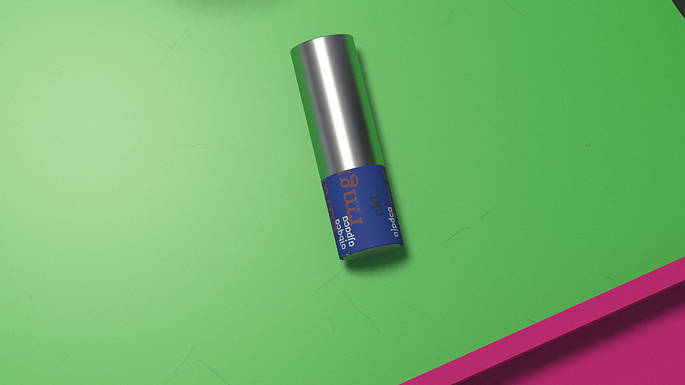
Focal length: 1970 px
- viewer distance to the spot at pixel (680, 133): 644 mm
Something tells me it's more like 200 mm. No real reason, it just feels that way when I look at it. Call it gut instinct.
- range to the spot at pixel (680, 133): 644 mm
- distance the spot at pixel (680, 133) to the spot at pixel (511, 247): 67 mm
